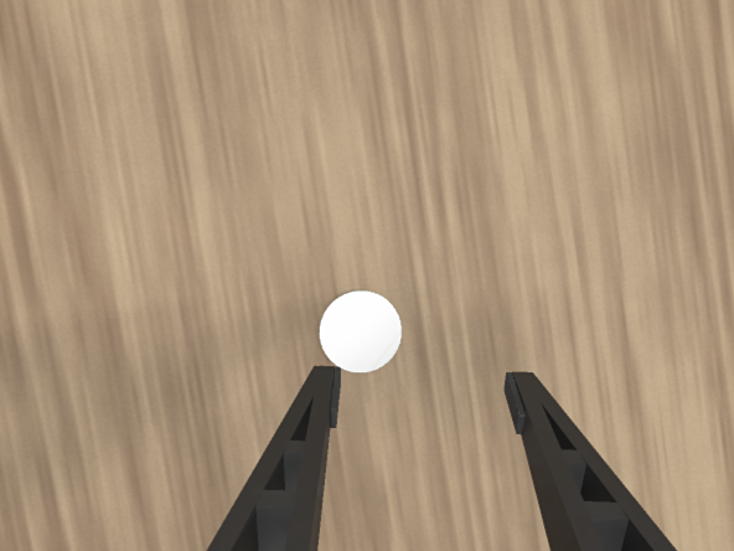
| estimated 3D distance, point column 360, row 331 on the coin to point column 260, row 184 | 4.9 cm |
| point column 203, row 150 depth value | 18 cm |
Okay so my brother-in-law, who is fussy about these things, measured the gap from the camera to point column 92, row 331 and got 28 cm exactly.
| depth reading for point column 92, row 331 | 28 cm |
